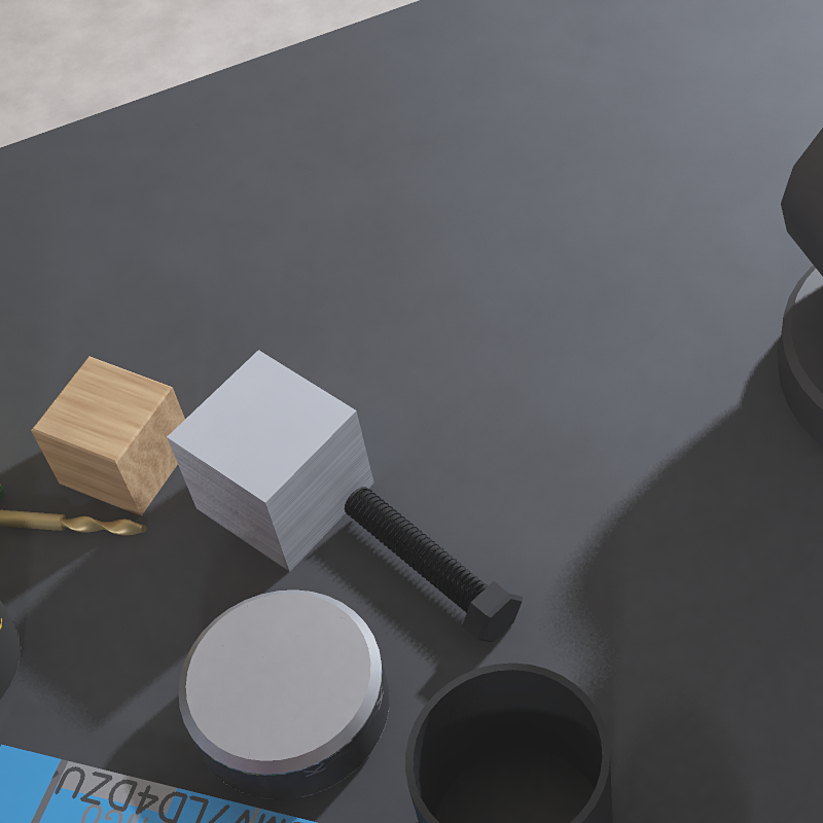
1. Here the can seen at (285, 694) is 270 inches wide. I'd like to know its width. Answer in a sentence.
About 3.3 inches, going by the photo. Is 270 inches a typo?
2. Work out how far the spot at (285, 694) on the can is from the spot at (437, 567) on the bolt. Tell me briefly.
~3.6 inches
